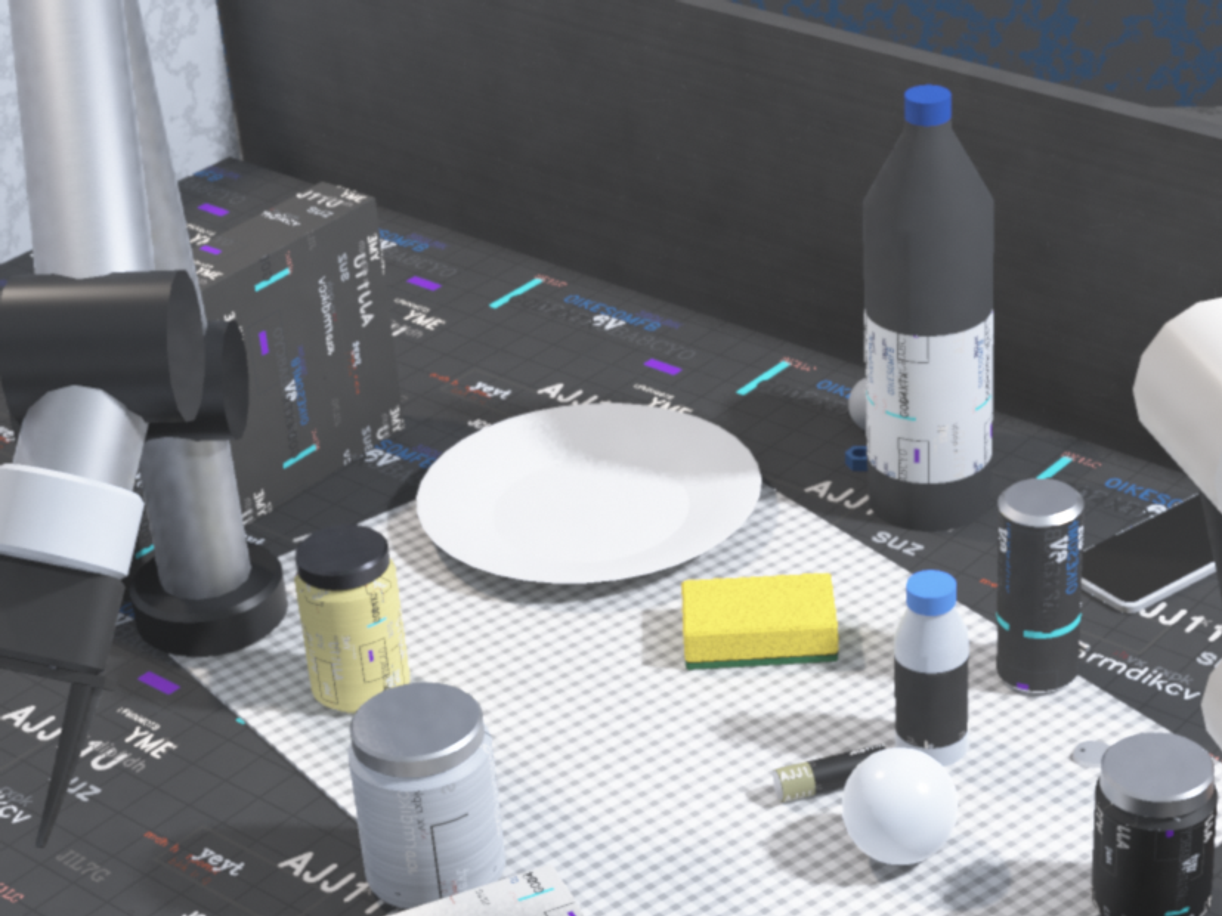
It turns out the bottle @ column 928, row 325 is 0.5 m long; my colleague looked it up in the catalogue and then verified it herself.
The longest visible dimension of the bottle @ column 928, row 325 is 0.5 m.
